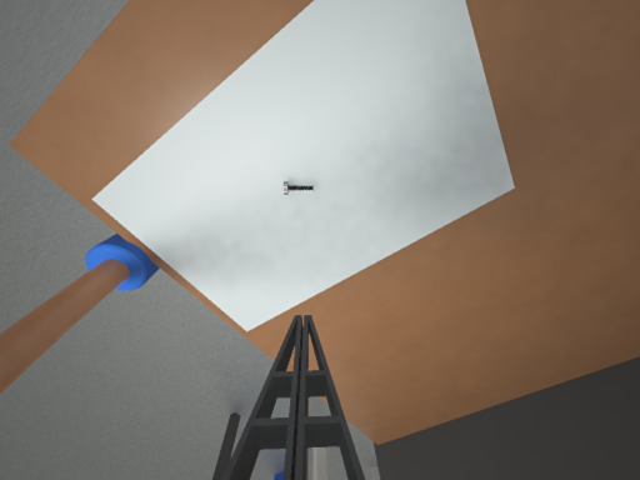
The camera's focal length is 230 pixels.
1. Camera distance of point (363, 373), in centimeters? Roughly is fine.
roughly 54 cm
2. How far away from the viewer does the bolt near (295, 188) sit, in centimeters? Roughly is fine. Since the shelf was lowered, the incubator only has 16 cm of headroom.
roughly 33 cm
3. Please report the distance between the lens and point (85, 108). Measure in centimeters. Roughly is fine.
roughly 29 cm
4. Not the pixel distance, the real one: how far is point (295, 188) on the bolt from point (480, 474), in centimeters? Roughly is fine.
roughly 79 cm
